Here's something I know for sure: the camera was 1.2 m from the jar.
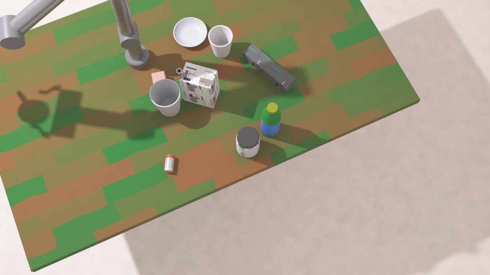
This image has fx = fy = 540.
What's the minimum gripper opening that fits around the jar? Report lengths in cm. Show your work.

Depth ≈ 120.0 cm (as stated)
Edges: (236, 142), (259, 142)
Span in the image = 259 - 236 = 23 px
Real span = depth * span in the image / focal length = 120.0 * 23 / 540 = 5.1 cm
